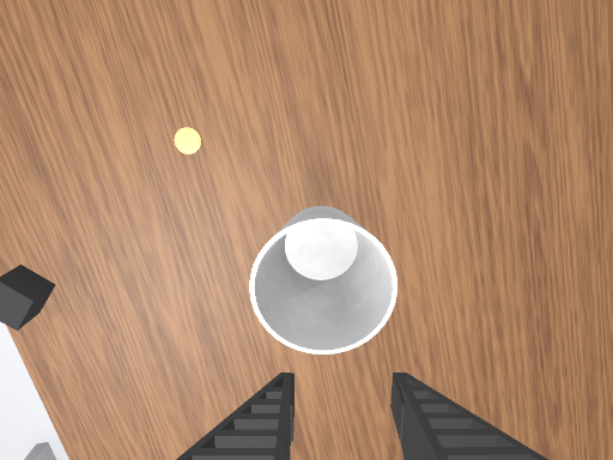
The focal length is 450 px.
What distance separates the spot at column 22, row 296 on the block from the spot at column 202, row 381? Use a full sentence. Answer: The Euclidean distance from the spot at column 22, row 296 on the block to the spot at column 202, row 381 measures 15.4 cm.
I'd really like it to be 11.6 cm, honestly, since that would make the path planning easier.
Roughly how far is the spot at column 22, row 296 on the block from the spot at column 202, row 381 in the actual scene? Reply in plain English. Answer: Straight-line distance, the spot at column 22, row 296 on the block to the spot at column 202, row 381: 15.4 cm.
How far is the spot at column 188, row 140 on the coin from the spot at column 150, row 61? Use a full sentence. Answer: From the spot at column 188, row 140 on the coin to the spot at column 150, row 61 it is 5.8 cm.
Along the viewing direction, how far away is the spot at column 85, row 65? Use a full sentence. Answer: The distance between the lens and the spot at column 85, row 65 is 31 cm.
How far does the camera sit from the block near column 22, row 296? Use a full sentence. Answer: The camera sees the block near column 22, row 296 at a depth of 32.8 cm.
